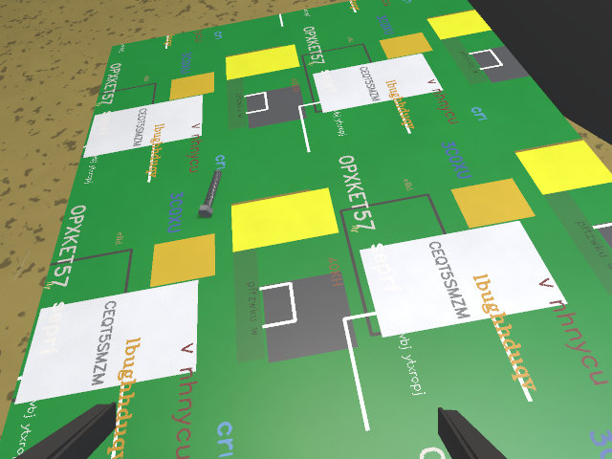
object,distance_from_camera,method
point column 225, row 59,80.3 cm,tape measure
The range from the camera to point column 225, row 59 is 80.3 cm.
